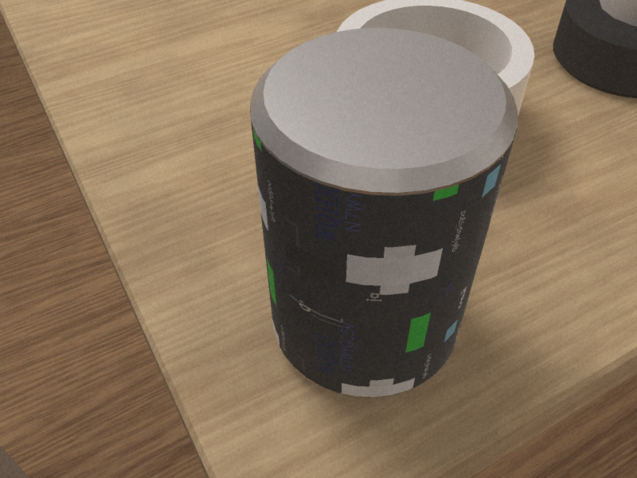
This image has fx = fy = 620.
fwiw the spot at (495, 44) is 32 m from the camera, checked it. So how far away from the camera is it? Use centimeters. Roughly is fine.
I think there's been a mix-up: it looks like 32 cm, not 32 m.

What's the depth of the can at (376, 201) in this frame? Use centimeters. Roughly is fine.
15 cm

